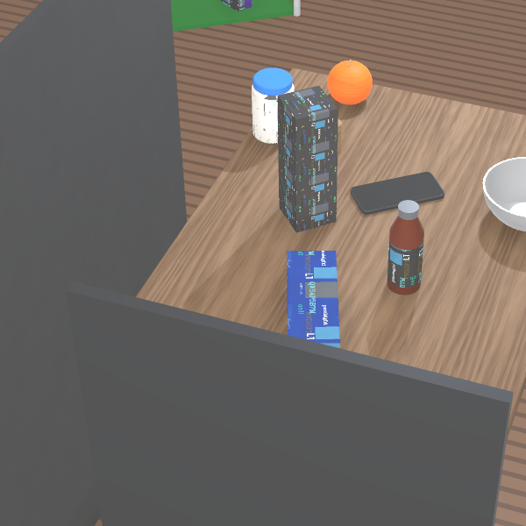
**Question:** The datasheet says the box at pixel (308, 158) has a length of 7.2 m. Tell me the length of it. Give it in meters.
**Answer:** Roughly 0.23 m. The 7.2 m figure must have the wrong number or unit.

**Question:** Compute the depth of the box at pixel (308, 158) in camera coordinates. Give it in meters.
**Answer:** 2.05 m.

